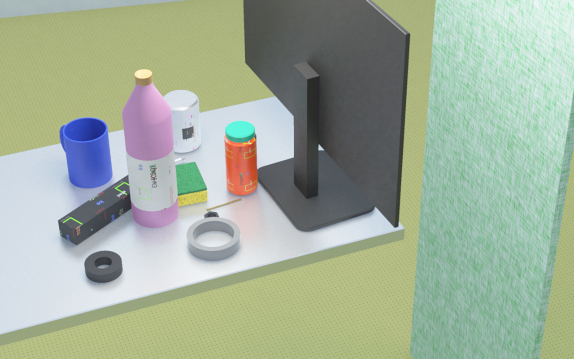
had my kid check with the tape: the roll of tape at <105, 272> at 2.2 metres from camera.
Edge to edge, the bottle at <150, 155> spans 0.1 metres.
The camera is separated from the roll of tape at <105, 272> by 2.2 metres.
